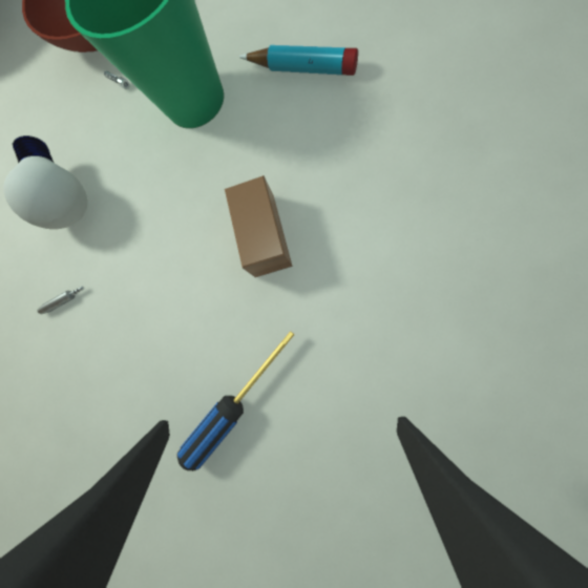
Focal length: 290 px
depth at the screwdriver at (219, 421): 20.5 cm
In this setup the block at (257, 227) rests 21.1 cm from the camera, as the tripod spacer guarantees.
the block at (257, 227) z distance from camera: 21.1 cm
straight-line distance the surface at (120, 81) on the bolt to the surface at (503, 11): 34.8 cm
